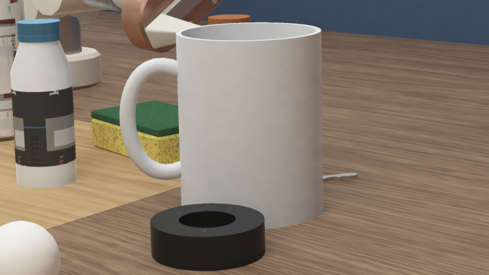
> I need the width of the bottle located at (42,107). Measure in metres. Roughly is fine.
0.04 m.
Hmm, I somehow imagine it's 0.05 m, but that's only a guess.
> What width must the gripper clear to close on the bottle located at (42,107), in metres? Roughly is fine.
0.04 m.
